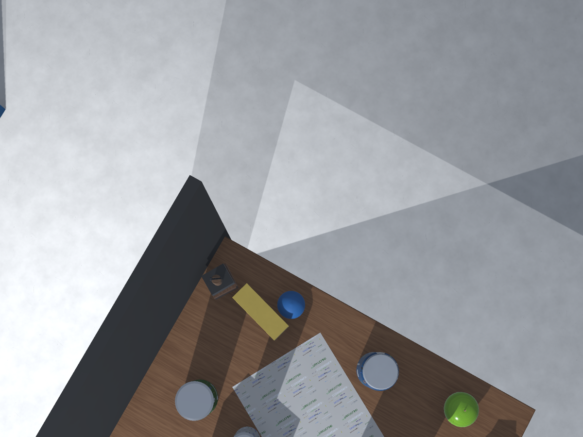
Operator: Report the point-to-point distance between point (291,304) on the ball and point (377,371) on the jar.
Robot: 0.22 m
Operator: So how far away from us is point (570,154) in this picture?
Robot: 2.52 m
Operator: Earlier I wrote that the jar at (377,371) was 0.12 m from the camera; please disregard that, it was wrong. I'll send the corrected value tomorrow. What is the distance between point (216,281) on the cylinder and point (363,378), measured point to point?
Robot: 0.33 m
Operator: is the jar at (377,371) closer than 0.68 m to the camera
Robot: No
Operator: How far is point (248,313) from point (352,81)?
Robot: 1.04 m
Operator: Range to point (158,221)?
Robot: 2.49 m
